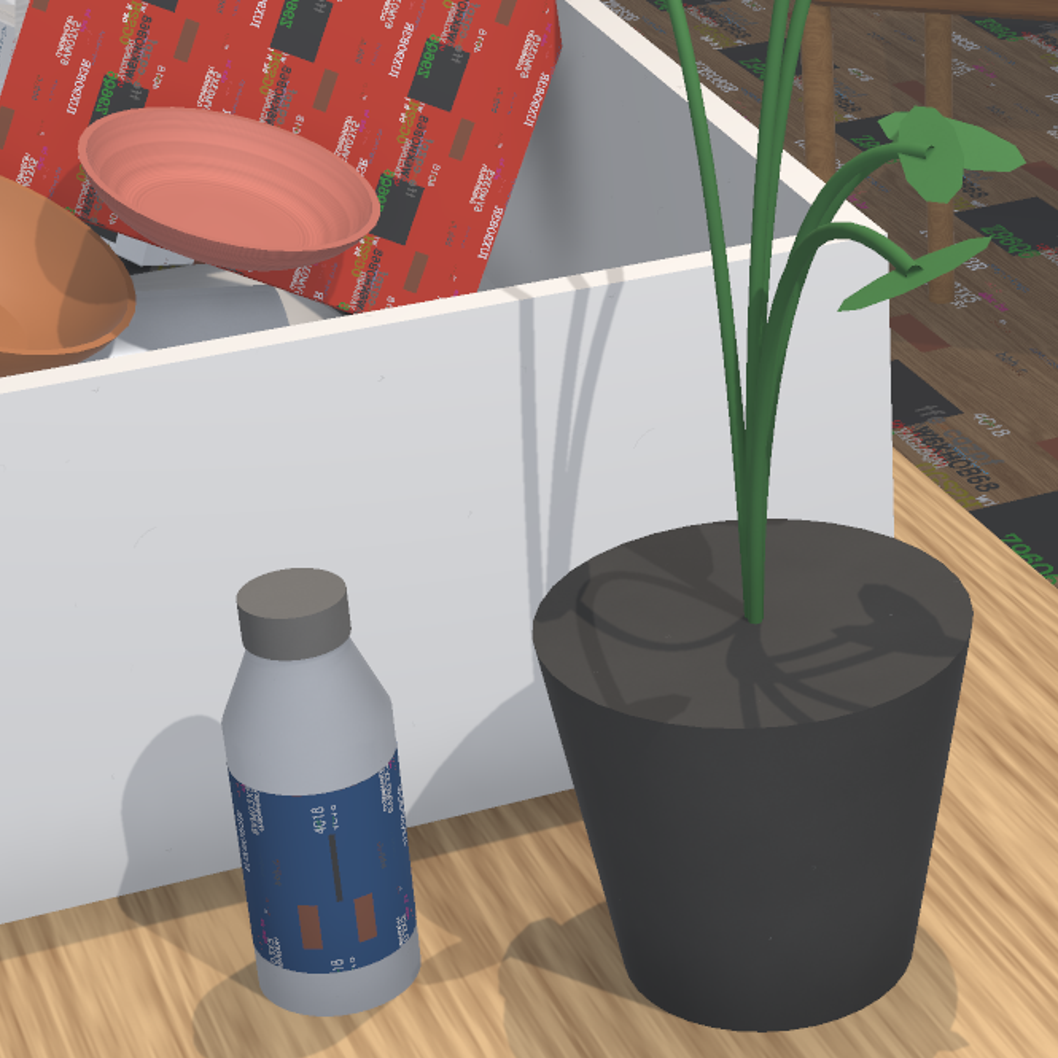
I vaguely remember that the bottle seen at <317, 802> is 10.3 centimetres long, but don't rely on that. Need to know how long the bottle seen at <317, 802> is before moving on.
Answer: Approximately 13.1 centimetres
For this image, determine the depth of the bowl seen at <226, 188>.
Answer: Approximately 115.2 centimetres
